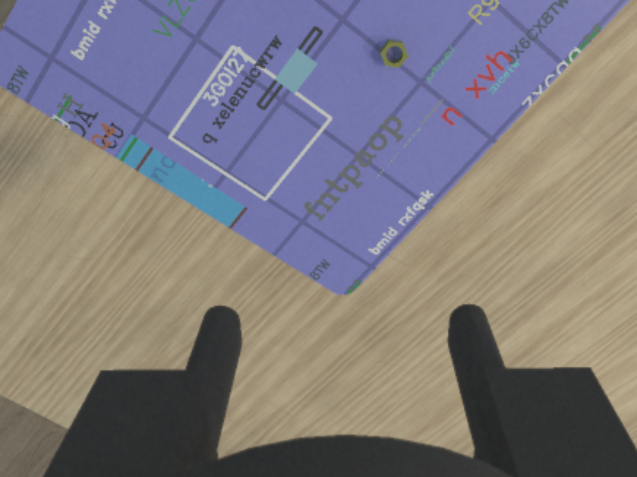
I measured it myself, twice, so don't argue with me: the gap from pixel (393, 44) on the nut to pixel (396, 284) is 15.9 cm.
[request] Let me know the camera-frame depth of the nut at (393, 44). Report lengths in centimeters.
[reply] approximately 30.4 cm
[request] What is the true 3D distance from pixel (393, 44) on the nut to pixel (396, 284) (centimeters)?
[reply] 15.9 cm
